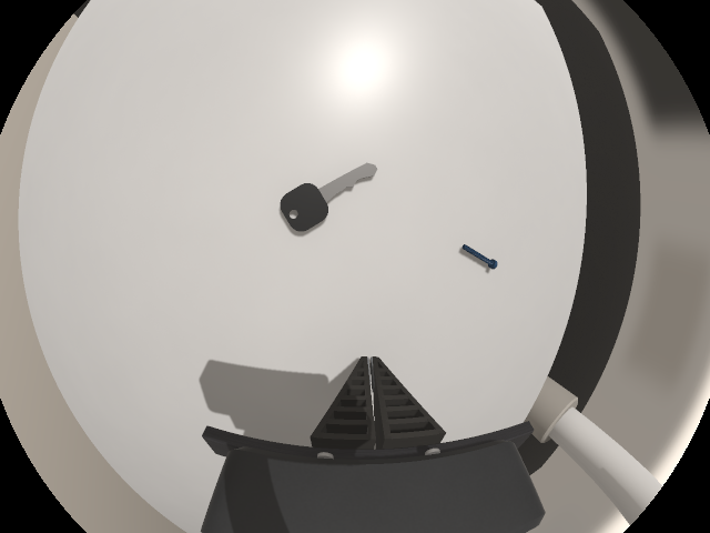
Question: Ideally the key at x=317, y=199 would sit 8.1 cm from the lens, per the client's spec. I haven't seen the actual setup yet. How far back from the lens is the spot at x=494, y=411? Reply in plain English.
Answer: Around 16.5 cm.

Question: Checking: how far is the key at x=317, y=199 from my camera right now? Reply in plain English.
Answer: Roughly 9.8 cm from the viewpoint.

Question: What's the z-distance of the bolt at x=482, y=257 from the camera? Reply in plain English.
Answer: Maybe 11.9 cm.

